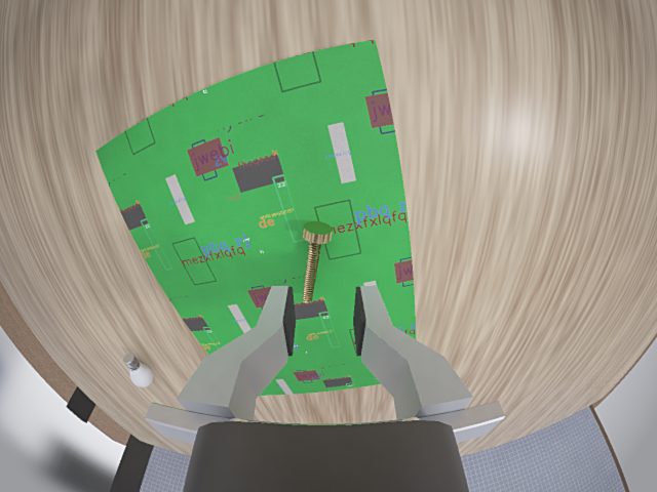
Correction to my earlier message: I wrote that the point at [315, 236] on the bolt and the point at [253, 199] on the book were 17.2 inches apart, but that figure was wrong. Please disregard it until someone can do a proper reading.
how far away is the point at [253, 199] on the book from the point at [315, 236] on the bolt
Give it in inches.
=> 1.2
